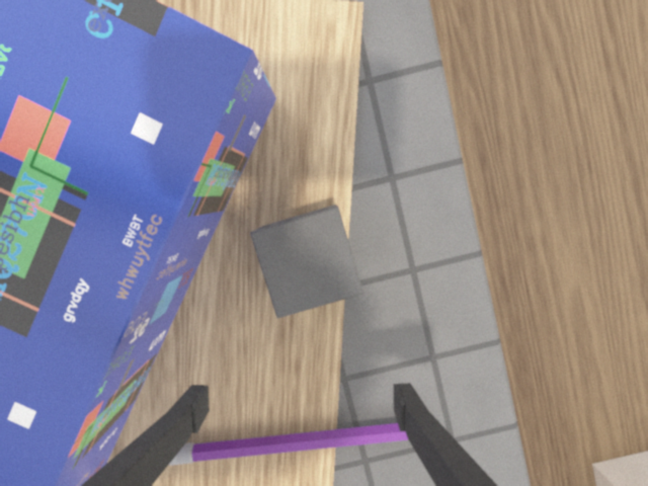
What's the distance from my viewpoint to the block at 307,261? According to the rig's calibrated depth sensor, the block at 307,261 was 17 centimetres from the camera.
The camera is 17 centimetres from the block at 307,261.
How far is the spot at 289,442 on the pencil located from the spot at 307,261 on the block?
Straight line: 10.2 centimetres.
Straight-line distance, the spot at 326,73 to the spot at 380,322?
I get 12.6 centimetres.
